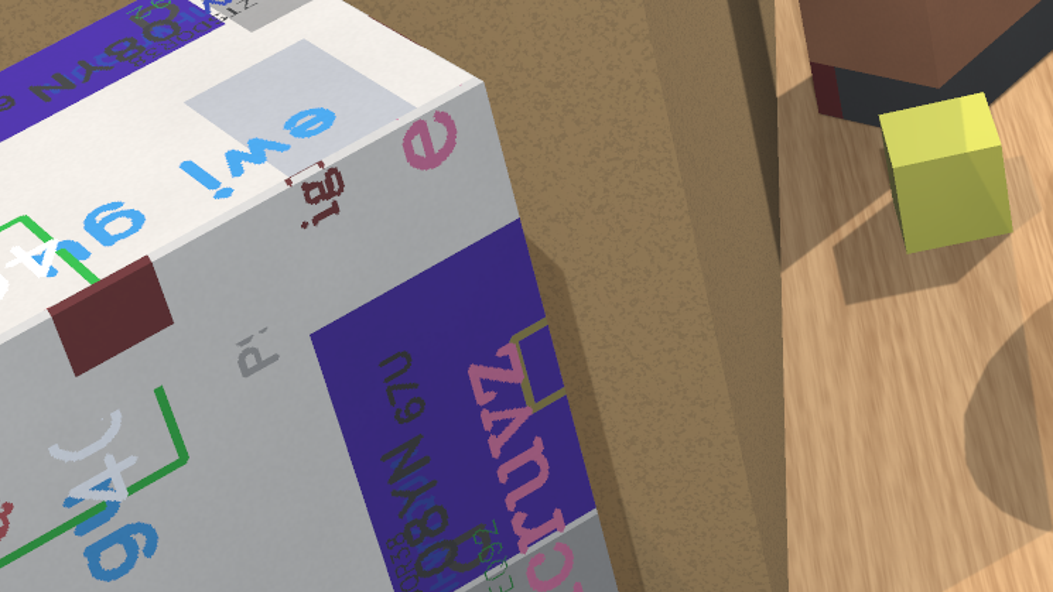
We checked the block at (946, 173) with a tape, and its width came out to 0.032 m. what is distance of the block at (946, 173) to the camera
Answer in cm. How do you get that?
Real size ≈ 3.2 cm (given)
Edges: (891, 184), (1003, 161)
Apparent size = √((1003 - 891)² + (184 - 161)²) = 114 px
Focal length ≈ 2630 px
Distance = focal length × real size / apparent size = 2630 × 3.2 / 114 = 73.8 cm
